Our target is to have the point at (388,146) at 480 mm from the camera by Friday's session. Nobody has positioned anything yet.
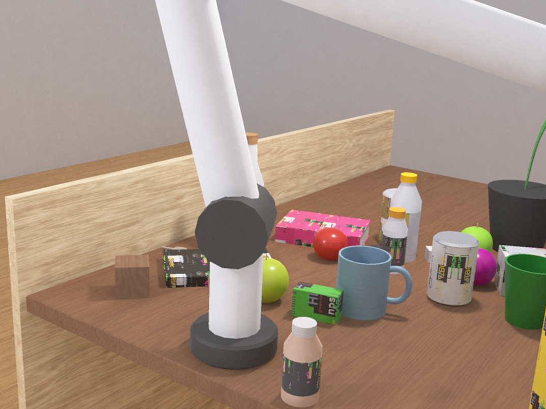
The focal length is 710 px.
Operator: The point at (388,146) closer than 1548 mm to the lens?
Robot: No.
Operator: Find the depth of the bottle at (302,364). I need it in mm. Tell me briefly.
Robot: 856 mm from the camera.
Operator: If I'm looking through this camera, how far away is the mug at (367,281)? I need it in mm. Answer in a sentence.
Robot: Its depth is about 1096 mm.
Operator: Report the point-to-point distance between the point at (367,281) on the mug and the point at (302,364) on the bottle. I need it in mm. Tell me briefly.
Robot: 274 mm or so.
